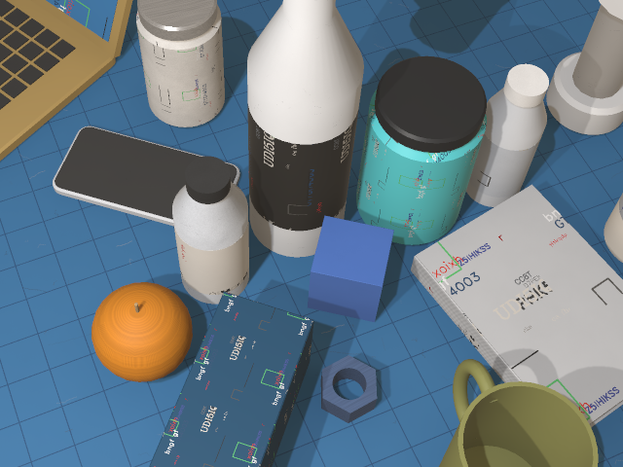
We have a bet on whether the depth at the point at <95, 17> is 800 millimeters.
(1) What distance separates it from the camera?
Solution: Roughly 866 millimeters
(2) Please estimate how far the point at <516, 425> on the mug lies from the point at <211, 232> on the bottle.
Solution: Roughly 243 millimeters
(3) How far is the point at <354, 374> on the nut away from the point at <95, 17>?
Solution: Roughly 387 millimeters
